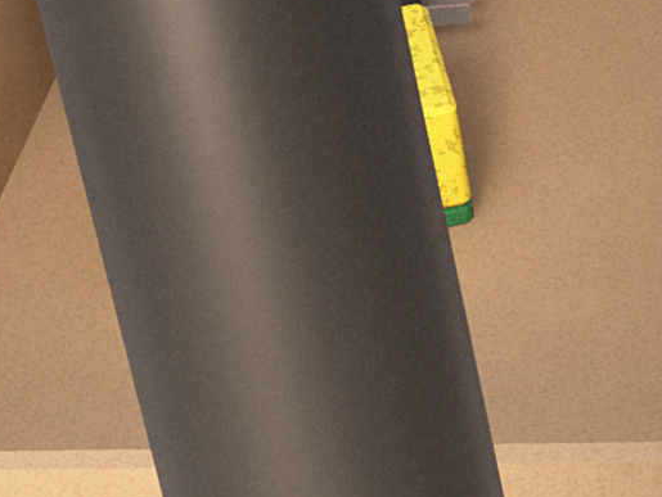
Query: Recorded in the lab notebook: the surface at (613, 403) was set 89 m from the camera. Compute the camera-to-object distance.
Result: It looks closer to 89.2 cm, so I'd double-check that 89 m.
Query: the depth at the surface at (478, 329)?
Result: about 93 cm
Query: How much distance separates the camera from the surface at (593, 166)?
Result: about 98.9 cm
